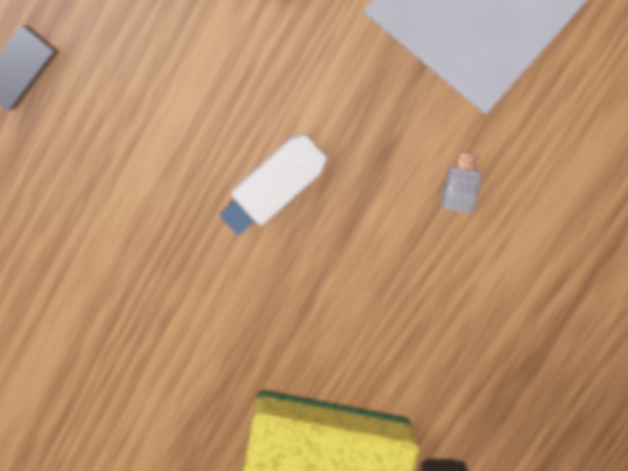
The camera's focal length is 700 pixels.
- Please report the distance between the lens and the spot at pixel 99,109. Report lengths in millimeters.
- 309 mm
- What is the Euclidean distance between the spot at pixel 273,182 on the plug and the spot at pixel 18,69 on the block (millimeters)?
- 122 mm
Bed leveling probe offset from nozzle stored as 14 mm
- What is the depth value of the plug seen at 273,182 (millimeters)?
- 306 mm
